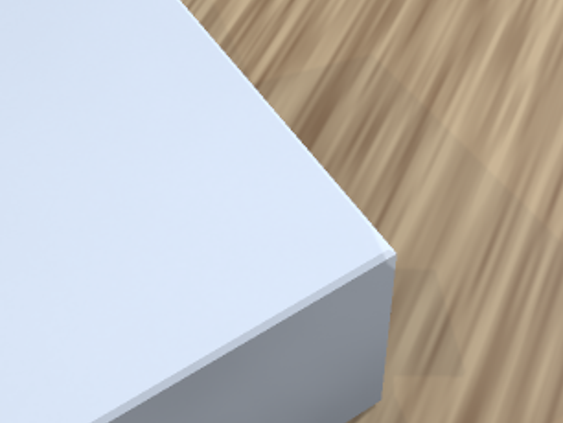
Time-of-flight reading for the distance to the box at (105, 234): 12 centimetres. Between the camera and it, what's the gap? 12 centimetres
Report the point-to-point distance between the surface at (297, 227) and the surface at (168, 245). ~1.8 centimetres
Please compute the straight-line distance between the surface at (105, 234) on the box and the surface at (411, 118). ~9.7 centimetres
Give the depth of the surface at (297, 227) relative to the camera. ~11.9 centimetres
